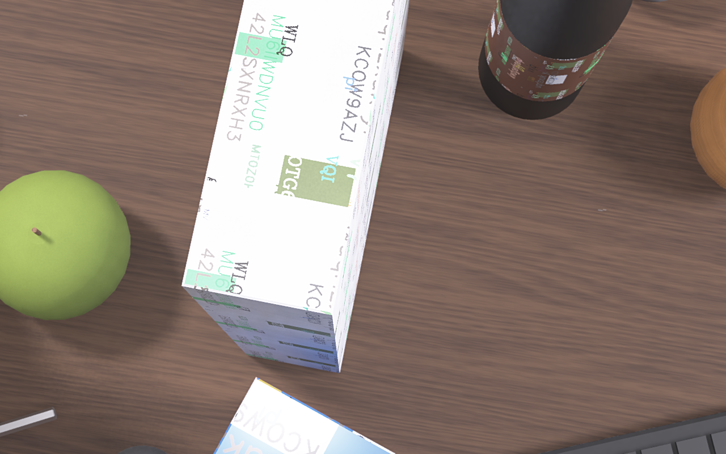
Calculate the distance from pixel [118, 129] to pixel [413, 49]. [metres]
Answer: Estimated: 0.171 m.
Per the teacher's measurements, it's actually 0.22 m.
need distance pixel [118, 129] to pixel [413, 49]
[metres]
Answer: It comes to 0.22 m.
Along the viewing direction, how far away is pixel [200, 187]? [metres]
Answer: That's 0.972 m.
